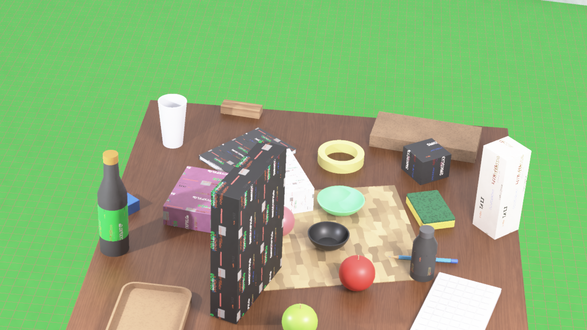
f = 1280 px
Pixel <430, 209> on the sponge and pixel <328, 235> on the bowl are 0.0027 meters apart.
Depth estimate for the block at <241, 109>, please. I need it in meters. Its depth is about 3.11 meters.
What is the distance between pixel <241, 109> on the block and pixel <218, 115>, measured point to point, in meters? It's about 0.06 meters.
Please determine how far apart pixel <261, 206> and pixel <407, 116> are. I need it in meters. ~0.78 meters
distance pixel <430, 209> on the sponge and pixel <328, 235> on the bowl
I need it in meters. I think there's been a mix-up: it looks like 0.24 meters, not 0.0027 meters.
